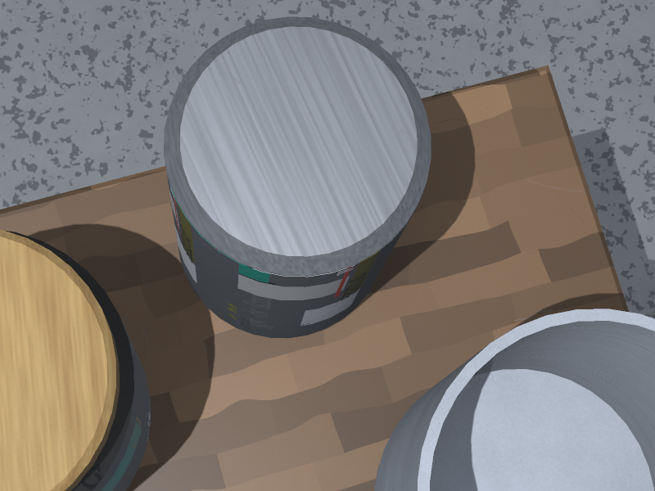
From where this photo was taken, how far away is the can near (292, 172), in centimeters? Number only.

37

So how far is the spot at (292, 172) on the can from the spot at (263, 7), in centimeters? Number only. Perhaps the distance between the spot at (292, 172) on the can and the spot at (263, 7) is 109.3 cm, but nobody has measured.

111.2

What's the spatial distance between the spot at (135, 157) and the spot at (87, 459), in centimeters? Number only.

107.8

